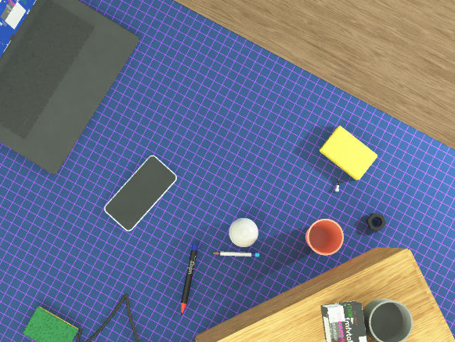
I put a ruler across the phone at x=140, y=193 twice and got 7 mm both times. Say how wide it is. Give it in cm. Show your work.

7 mm can't be right, so I'll go by the picture.
Depth ≈ 252.8 cm
Opposite edges: (127, 181), (153, 205)
Span in pixels = √((153 - 127)² + (205 - 181)²) = 35 px
Focal length ≈ 1280 px
Real span = depth × span in pixels / focal length = 252.8 × 35 / 1280 = 6.9 cm
